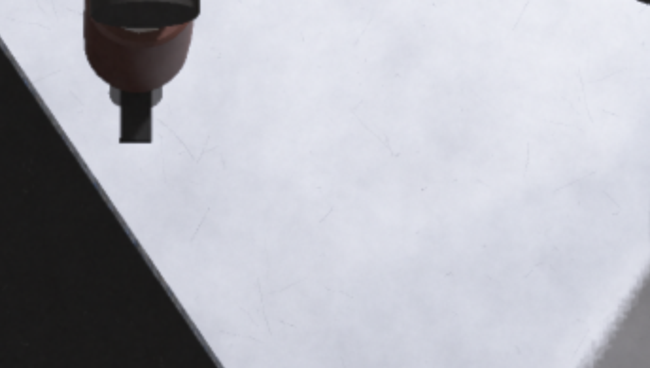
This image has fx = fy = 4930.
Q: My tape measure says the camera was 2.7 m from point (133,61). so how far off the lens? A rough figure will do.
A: 2.7 m
